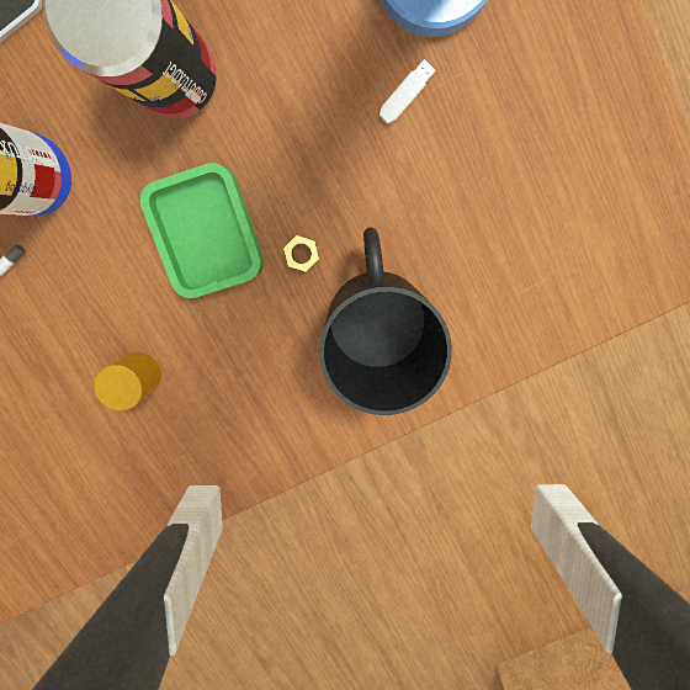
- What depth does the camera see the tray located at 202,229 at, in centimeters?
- Approximately 41.5cm
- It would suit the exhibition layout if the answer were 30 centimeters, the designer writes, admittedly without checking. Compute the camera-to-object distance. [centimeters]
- Approximately 41.5cm
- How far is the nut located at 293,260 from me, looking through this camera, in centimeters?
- Approximately 40.9cm
